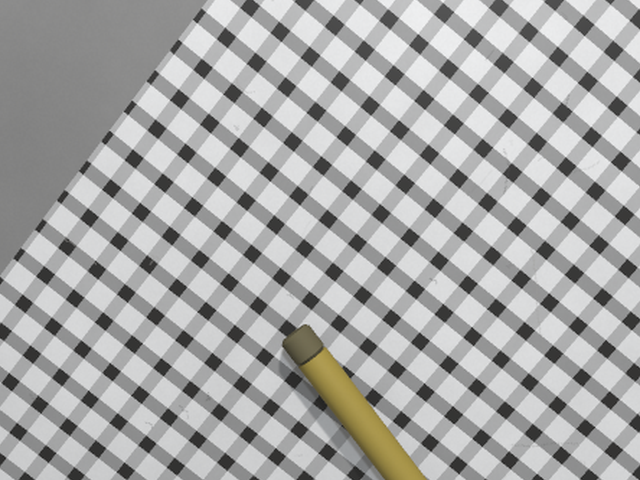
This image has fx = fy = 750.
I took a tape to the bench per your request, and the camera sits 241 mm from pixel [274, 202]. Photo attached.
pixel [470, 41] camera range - 234 mm
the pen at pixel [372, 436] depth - 233 mm
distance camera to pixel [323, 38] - 237 mm
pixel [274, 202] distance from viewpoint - 241 mm
